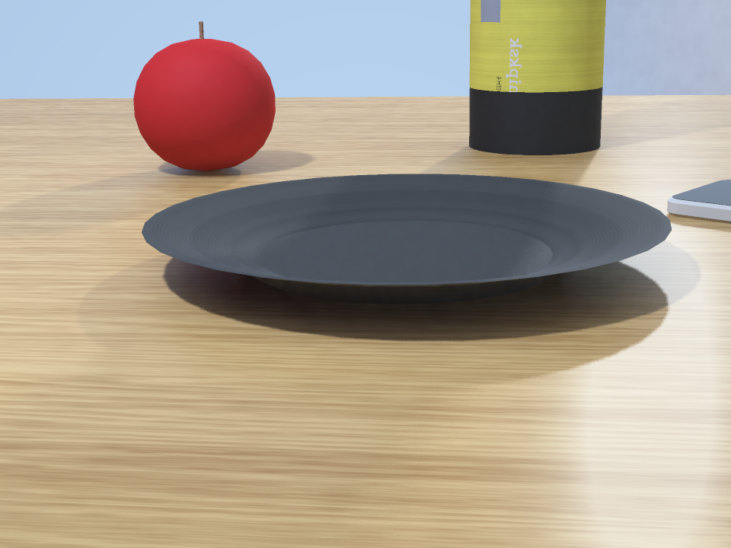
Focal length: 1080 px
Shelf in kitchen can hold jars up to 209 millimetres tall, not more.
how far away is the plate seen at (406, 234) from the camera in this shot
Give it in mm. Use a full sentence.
The distance between the lens and the plate seen at (406, 234) is 458 millimetres.
